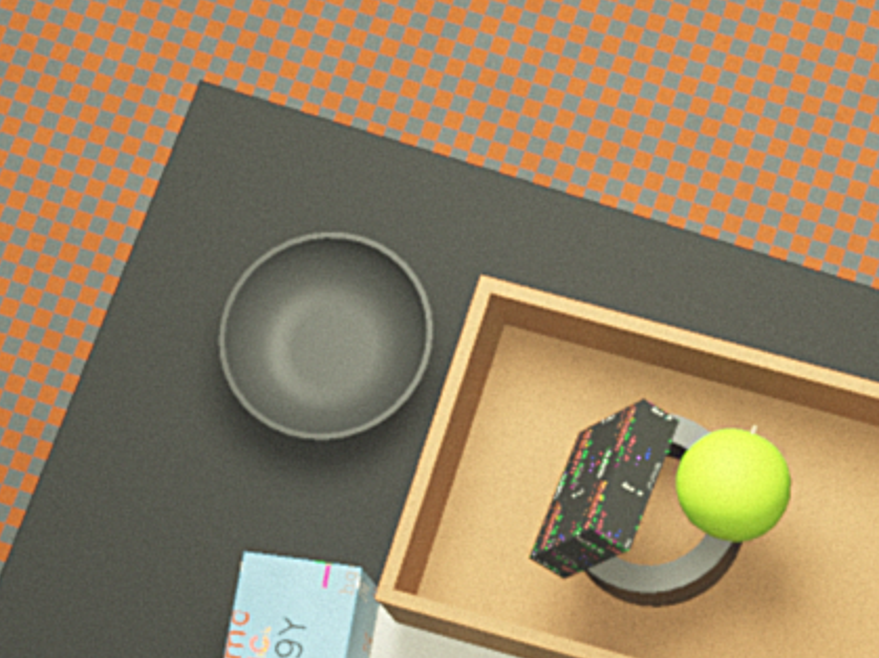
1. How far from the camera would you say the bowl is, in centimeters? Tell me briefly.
Somewhere near 202 centimetres.
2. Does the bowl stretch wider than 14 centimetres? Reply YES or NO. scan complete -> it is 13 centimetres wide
NO
